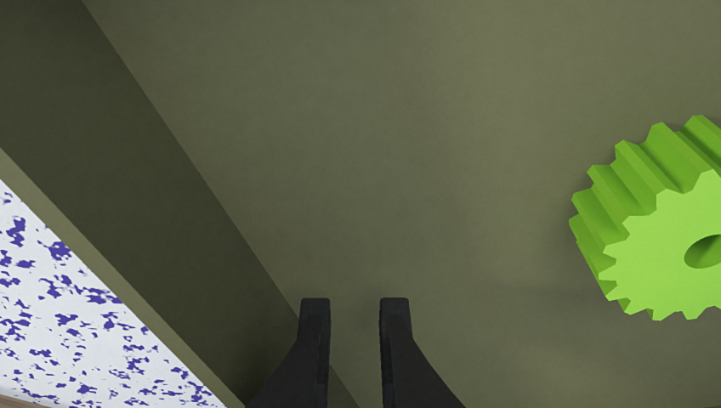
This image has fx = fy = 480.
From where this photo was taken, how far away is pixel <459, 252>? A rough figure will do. 0.13 metres
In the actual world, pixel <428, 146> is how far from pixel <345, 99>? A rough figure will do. 0.02 metres
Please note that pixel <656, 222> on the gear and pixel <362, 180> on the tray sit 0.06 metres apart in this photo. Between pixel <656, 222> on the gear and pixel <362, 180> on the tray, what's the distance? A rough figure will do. 0.06 metres
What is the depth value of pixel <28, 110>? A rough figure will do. 0.07 metres
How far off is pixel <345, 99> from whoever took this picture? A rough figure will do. 0.1 metres
